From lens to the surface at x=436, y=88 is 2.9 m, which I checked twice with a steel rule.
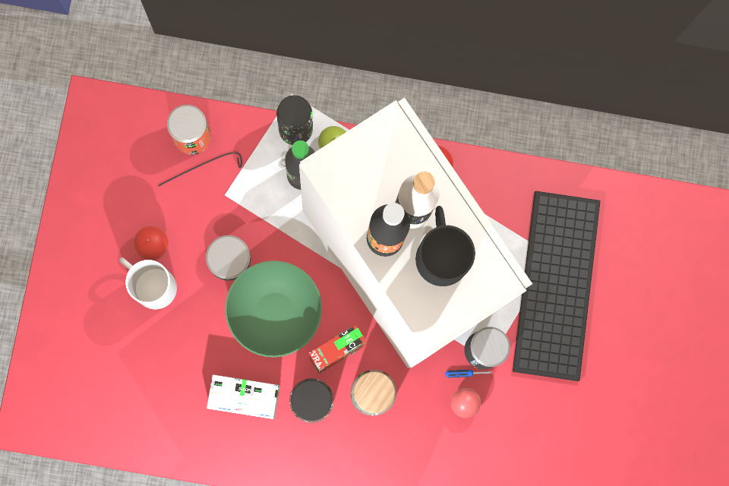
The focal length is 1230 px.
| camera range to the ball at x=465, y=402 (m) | 2.04 |
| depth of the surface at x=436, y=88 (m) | 2.9 |
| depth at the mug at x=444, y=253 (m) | 1.73 |
